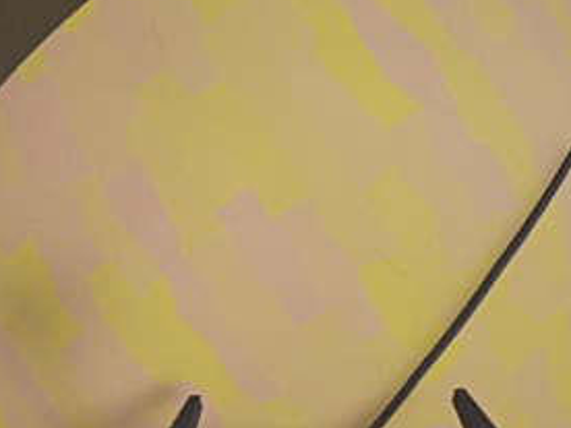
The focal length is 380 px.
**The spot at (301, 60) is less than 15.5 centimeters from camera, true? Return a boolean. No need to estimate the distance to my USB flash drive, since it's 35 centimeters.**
true

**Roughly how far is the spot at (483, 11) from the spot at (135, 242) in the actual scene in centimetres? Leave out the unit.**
17.4

